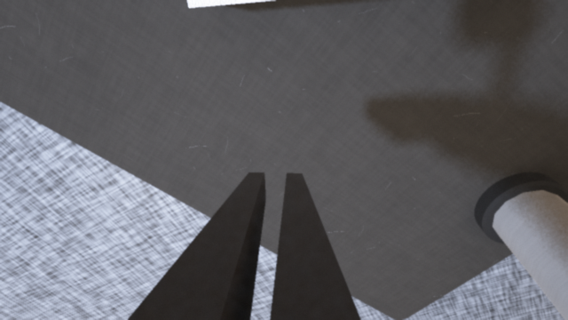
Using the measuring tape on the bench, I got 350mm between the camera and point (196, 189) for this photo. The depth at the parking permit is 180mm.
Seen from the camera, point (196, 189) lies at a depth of 350mm.
